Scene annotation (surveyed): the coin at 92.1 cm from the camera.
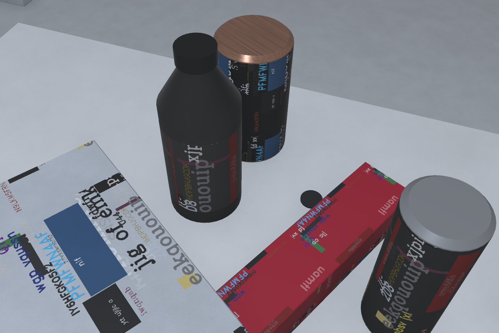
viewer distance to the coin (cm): 92.1
